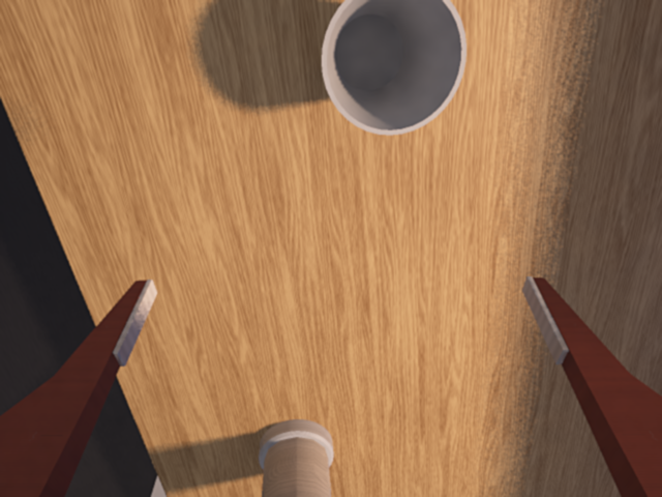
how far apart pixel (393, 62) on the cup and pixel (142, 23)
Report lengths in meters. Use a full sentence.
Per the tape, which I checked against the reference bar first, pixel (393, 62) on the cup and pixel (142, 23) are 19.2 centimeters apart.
The vector from pixel (393, 62) on the cup to pixel (142, 23) has a length of 0.192 meters.
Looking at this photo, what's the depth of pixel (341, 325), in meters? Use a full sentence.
The distance from the camera to pixel (341, 325) is 0.461 meters.
